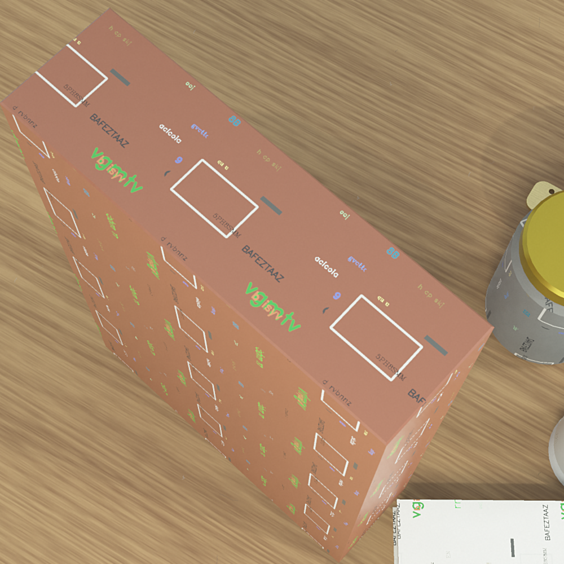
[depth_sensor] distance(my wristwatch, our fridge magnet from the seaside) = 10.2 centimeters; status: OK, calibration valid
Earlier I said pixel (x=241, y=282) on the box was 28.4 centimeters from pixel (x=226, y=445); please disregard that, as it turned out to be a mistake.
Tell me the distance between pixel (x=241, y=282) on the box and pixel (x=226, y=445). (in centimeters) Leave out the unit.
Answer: 27.1
